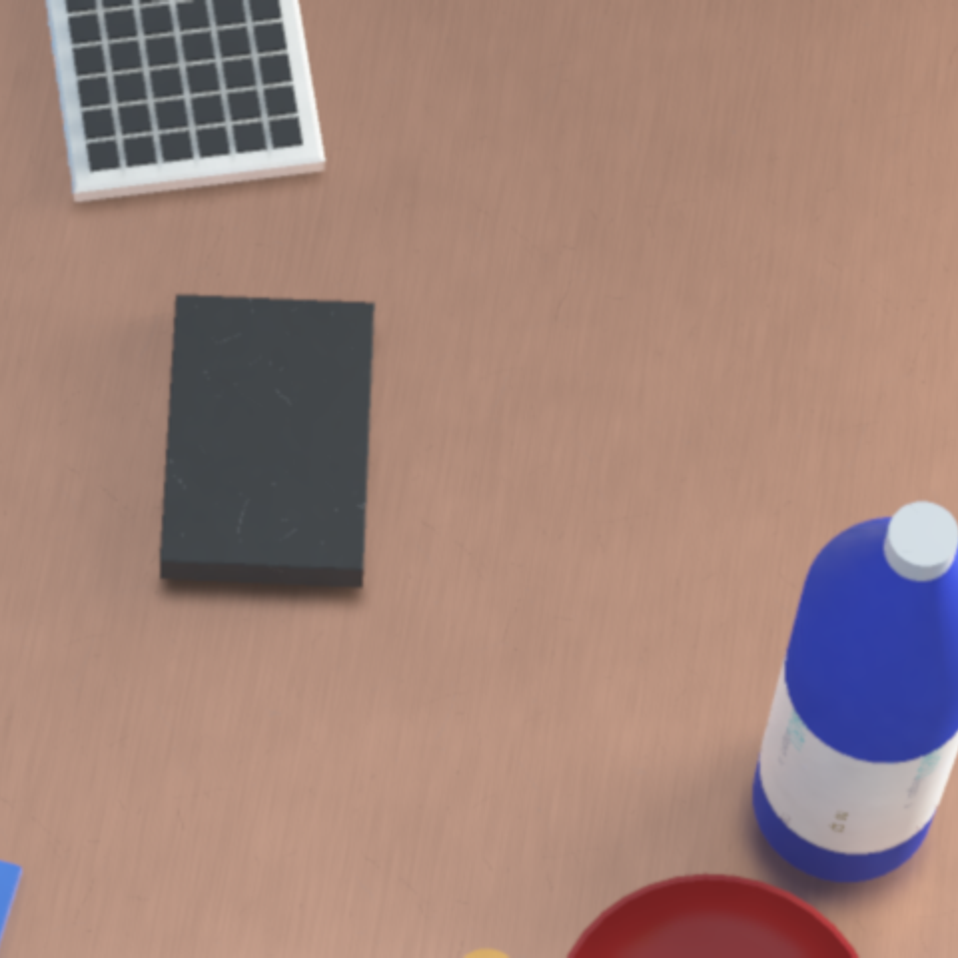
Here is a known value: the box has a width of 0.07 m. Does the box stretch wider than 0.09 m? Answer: no
